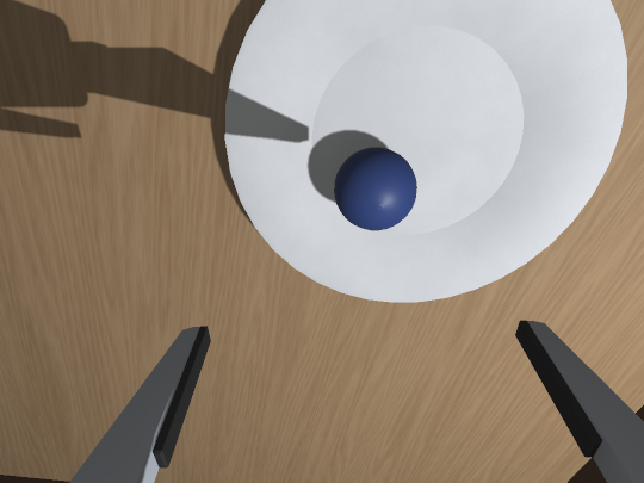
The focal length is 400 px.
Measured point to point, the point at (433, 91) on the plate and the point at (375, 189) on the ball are 63 mm apart.
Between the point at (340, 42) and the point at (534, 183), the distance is 131 mm.
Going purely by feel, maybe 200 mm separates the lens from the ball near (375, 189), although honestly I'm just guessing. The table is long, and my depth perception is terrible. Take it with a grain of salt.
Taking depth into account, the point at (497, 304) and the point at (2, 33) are 323 mm apart.
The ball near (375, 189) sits 184 mm from the camera.
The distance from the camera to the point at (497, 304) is 278 mm.
